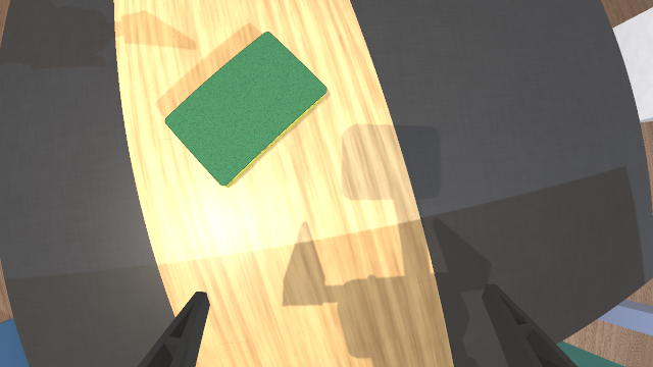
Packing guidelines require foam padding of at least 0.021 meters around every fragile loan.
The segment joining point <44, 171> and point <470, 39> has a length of 0.456 meters.
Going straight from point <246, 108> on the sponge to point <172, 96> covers 0.077 meters.
